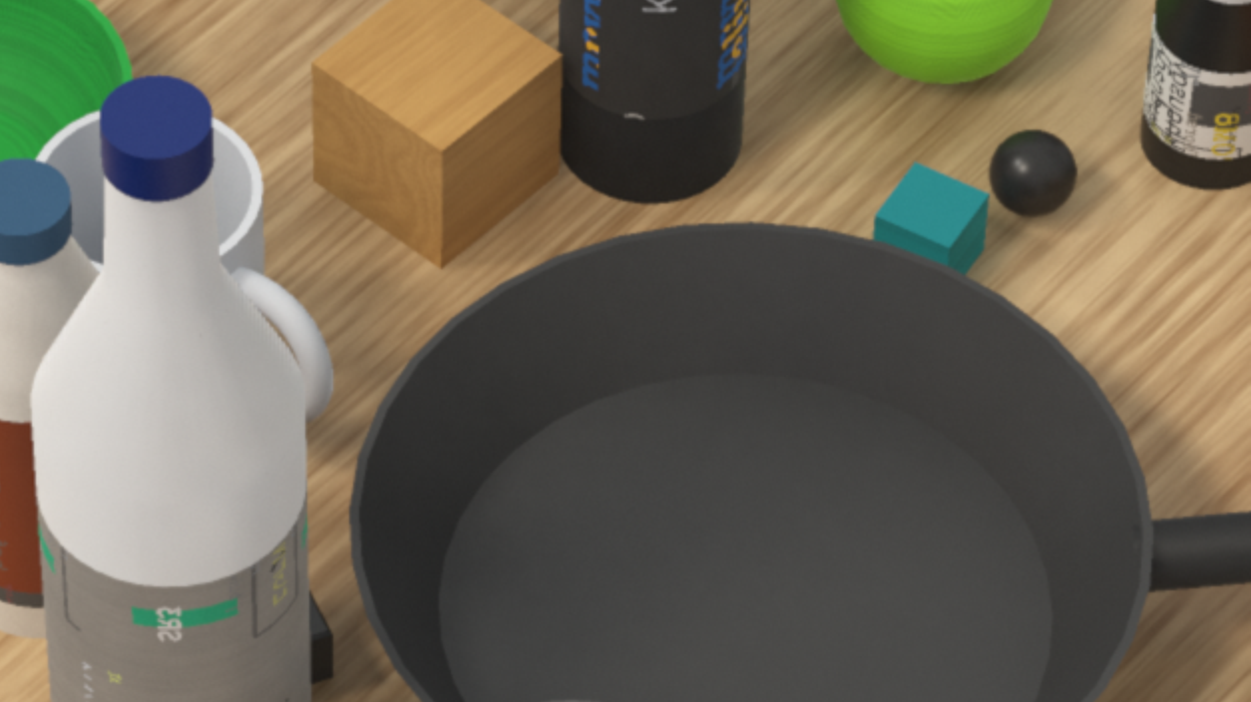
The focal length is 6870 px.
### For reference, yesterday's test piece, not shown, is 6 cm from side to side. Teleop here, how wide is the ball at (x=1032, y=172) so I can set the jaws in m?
0.03

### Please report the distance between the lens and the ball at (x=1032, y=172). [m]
2.17

